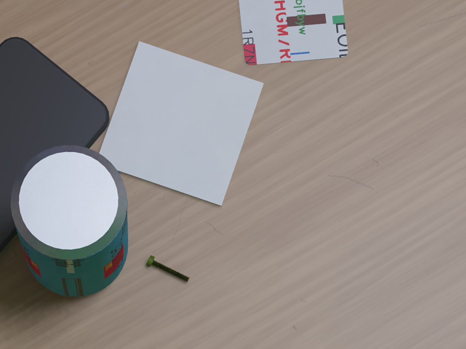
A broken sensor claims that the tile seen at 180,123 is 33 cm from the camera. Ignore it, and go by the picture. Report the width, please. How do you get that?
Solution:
Depth ≈ 114.9 cm
Edge pixels: (117, 102), (242, 145)
Span in pixels = sqrt((242 - 117)^2 + (145 - 102)^2) = 132 px
Focal length ≈ 2220 px
True span = depth * span in pixels / focal length = 114.9 * 132 / 2220 = 6.8 cm
